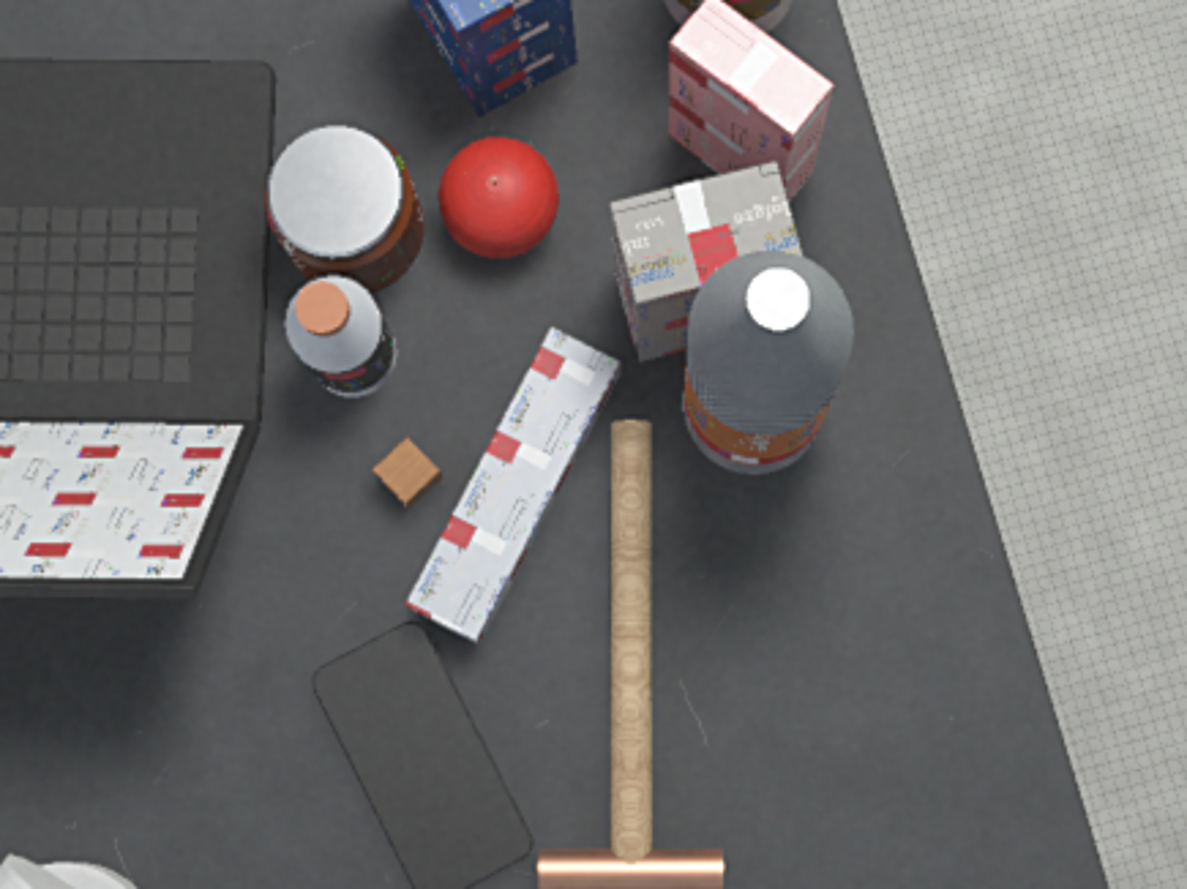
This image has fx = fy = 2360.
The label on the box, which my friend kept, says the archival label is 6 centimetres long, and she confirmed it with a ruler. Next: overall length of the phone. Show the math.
Depth ≈ 143.5 cm
Opposite edges: (361, 644), (481, 879)
Apparent size = √((481 - 361)² + (879 - 644)²) = 264 px
True size = depth · apparent size / focal length = 143.5 · 264 / 2360 = 16.1 cm
